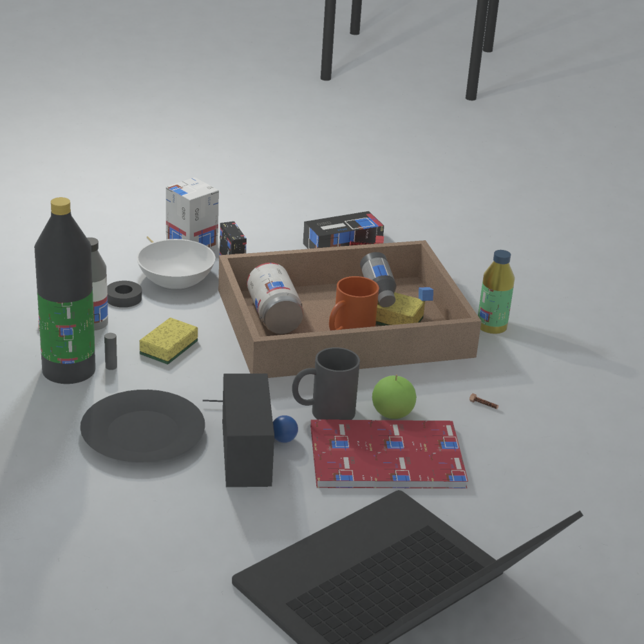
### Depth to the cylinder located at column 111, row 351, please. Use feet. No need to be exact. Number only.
7

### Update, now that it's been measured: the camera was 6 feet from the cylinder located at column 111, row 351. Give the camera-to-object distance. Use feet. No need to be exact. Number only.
6

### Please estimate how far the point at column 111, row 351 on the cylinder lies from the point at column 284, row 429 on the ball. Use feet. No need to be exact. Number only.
1

